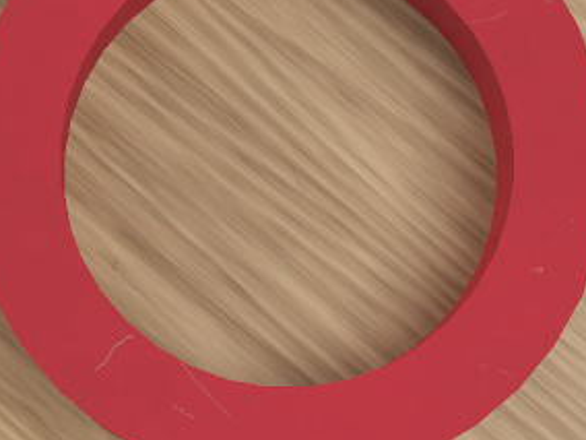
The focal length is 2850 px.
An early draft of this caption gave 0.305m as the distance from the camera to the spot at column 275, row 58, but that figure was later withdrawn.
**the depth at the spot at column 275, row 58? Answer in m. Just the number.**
0.503

